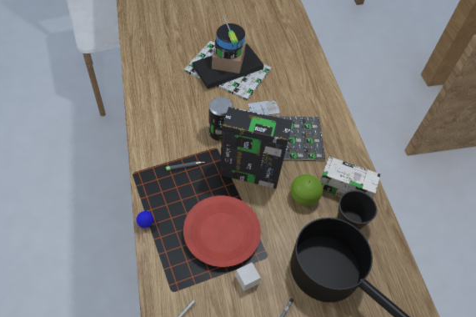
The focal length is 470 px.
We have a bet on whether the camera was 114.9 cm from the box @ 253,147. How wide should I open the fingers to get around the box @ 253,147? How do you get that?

Distance: about 112.5 cm
Edges: (222, 140), (284, 154)
Size in pixels = sqrt((284 - 222)^2 + (154 - 140)^2) = 64 px
True size = distance * size in pixels / focal length = 112.5 * 64 / 470 = 15.3 cm
